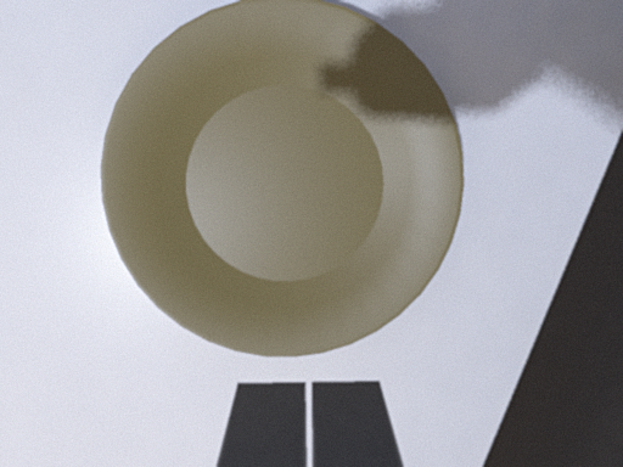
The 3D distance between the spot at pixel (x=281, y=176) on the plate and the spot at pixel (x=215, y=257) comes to 73mm.
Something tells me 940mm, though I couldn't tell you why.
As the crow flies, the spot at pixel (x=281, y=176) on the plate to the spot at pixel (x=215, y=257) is 73mm.
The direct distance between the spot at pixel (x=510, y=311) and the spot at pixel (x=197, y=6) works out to 308mm.
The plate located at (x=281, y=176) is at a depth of 341mm.
